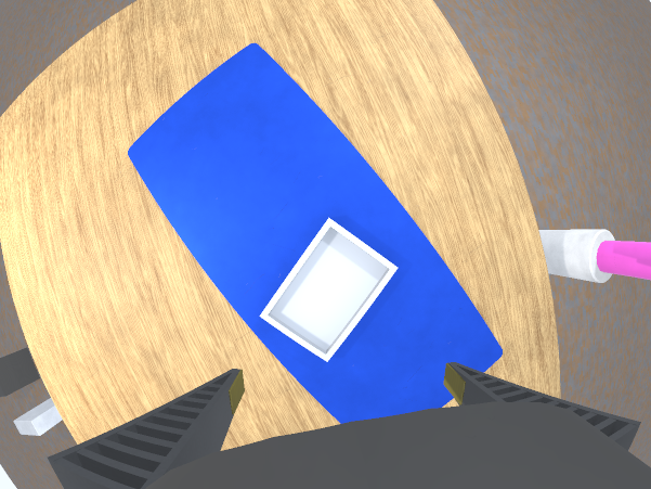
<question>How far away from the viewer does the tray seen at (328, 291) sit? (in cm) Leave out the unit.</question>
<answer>35.8</answer>
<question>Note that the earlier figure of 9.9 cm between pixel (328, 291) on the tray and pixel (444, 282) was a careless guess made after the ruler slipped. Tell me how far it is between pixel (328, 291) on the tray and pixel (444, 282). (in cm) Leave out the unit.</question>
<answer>14.9</answer>
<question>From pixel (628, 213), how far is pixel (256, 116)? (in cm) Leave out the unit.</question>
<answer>202.4</answer>
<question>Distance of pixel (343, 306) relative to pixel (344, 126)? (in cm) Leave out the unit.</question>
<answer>22.5</answer>
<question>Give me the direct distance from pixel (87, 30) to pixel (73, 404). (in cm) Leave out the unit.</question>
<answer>202.7</answer>
